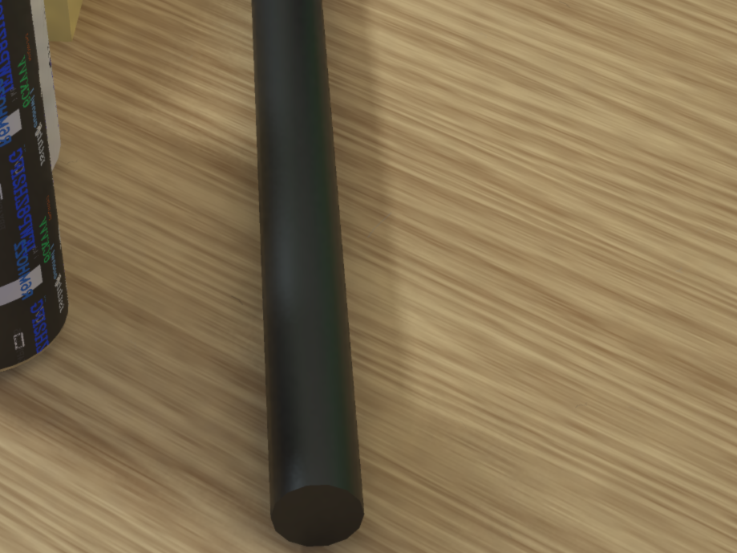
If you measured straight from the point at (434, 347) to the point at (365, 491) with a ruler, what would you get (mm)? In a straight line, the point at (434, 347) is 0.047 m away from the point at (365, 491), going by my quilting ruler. 47
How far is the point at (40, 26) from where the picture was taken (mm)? 485
